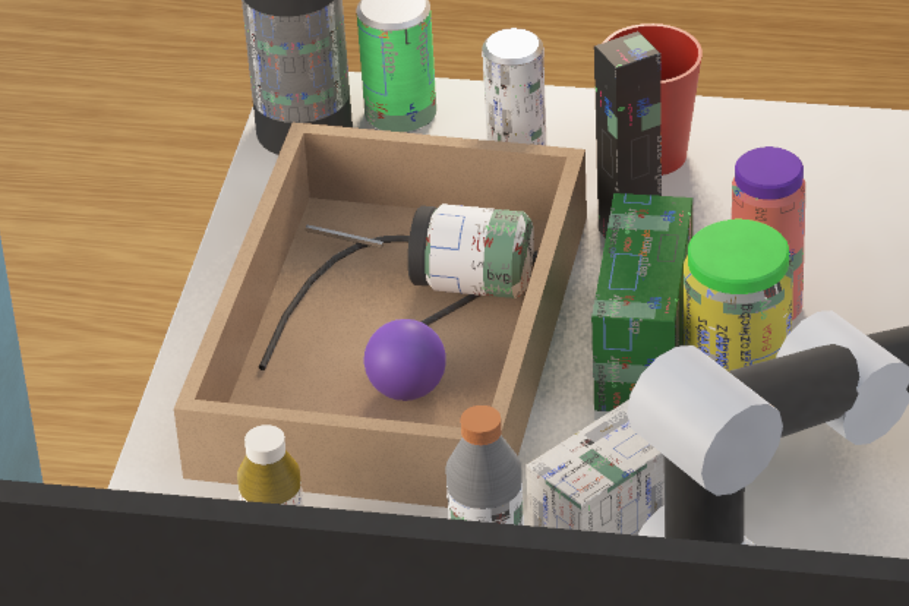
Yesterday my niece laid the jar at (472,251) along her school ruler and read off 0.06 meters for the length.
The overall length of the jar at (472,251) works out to 0.06 meters.
